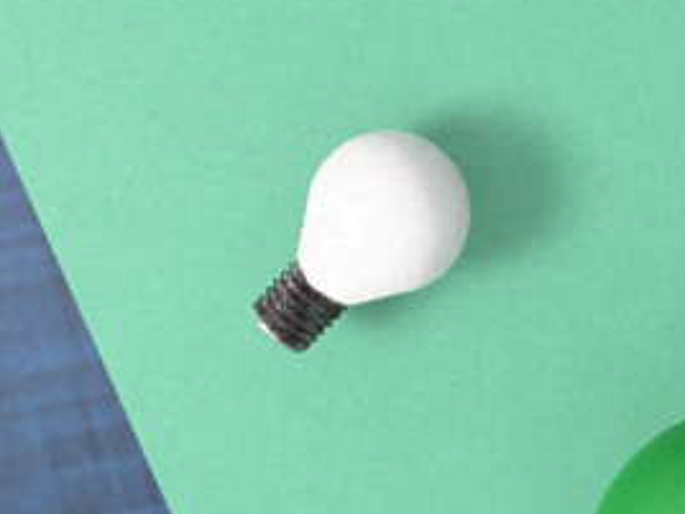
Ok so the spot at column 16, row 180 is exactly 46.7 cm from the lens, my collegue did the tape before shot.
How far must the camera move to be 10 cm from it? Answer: 36.7 cm
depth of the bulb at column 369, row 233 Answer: 40.4 cm
